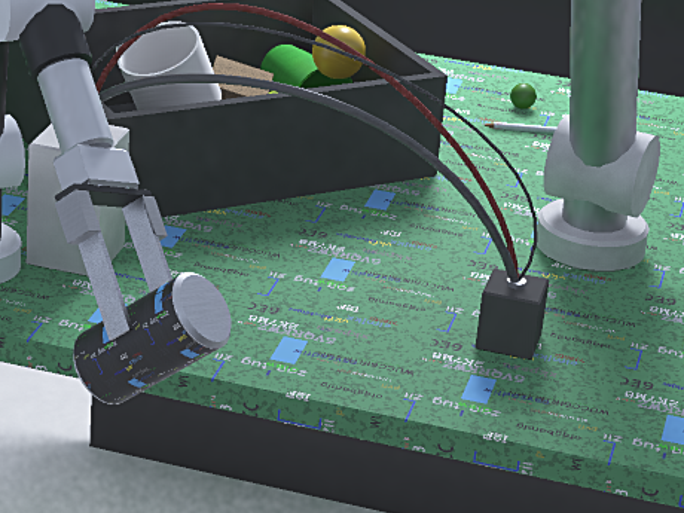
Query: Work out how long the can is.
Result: 0.4 ft
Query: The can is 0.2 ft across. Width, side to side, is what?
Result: 0.2 ft
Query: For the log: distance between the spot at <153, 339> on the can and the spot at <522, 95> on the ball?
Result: 3.1 ft
